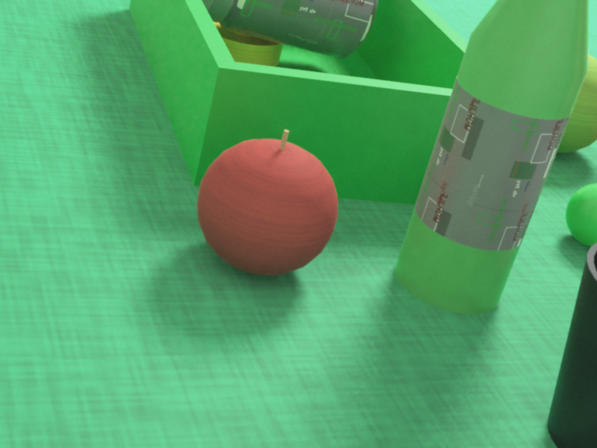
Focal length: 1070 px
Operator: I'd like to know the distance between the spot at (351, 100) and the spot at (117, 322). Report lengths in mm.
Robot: 212 mm
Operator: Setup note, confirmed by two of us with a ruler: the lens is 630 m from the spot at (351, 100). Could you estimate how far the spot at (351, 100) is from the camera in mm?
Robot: Roughly 626 mm. The 630 m figure must have the wrong number or unit.
